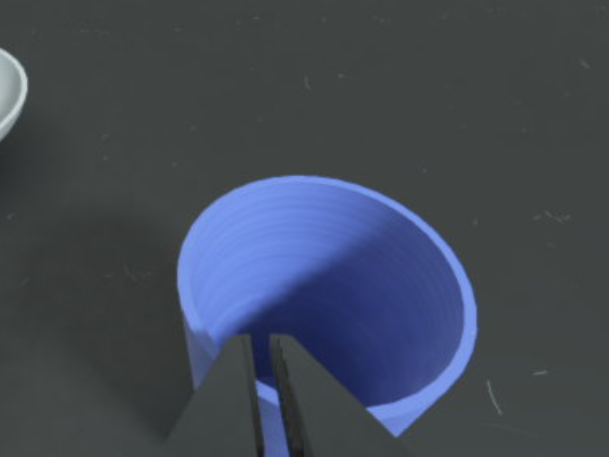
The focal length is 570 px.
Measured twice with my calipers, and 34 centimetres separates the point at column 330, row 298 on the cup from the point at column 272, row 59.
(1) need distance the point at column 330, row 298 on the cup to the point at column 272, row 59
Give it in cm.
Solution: 34 cm
